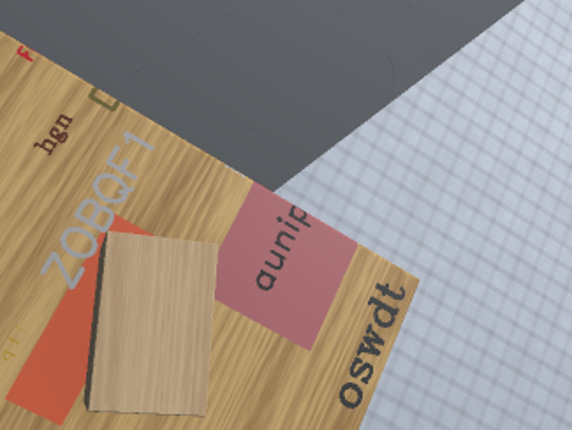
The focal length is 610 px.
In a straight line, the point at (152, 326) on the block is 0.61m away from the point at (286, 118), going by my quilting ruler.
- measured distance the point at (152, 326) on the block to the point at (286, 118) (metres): 0.61
